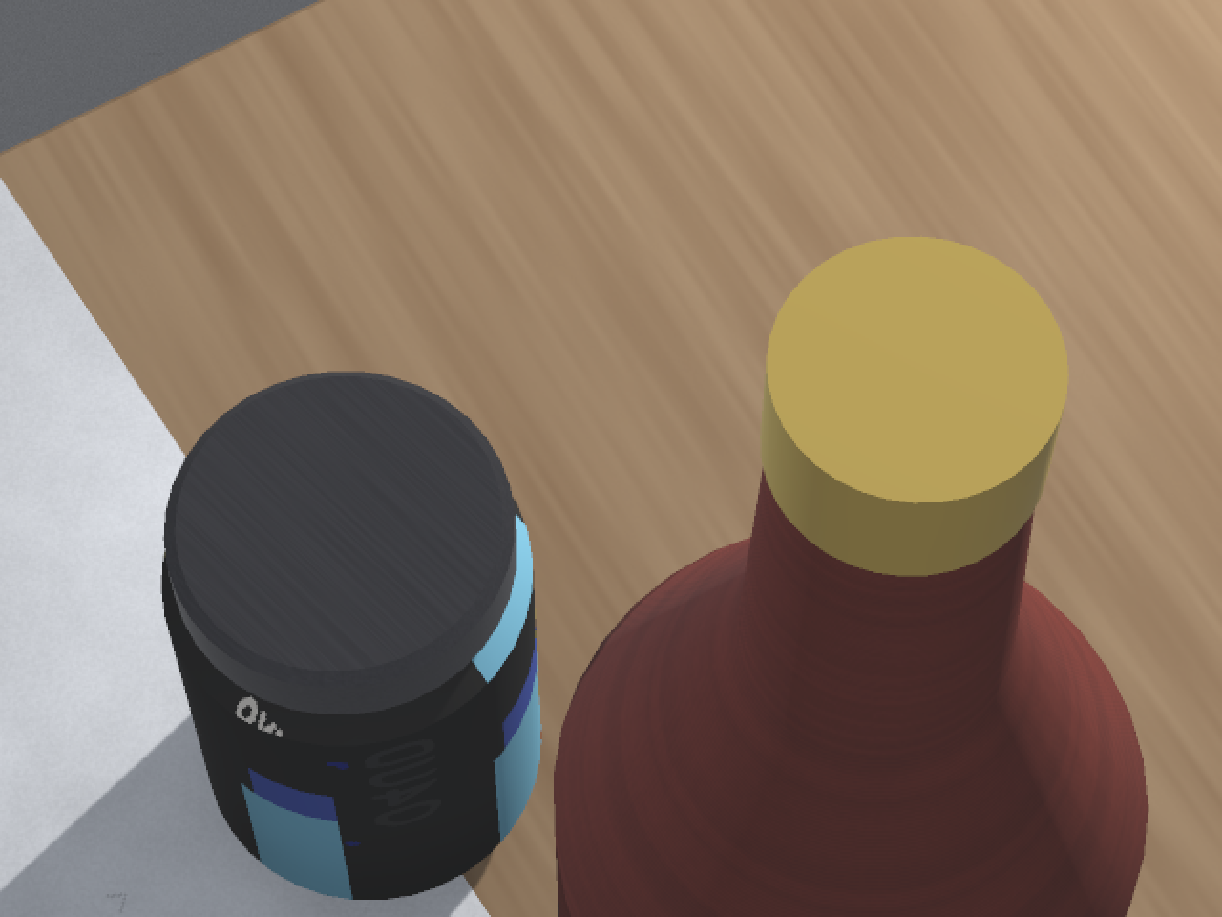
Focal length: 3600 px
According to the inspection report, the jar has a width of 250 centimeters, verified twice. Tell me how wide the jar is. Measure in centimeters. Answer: It looks closer to 5.9 centimeters, so I'd double-check that 250 centimeters.
